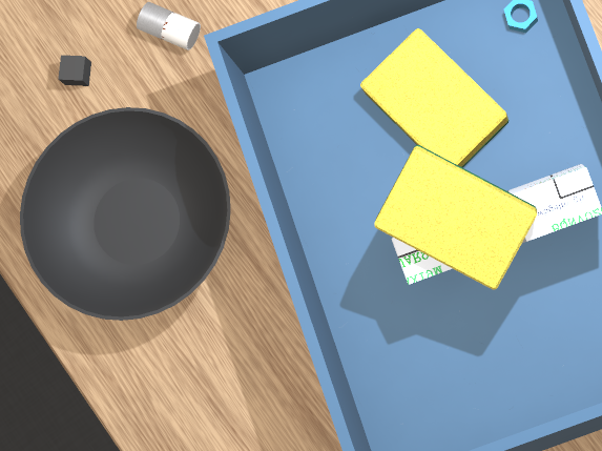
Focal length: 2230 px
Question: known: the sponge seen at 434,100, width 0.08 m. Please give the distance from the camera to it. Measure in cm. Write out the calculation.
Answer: True size = 8.0 cm (from the question)
Endpoints: (404, 132), (464, 73)
Apparent size = sqrt((464 - 404)^2 + (132 - 73)^2) = 84 px
Distance = focal length * true size / apparent size = 2230 * 8.0 / 84 = 212.4 cm
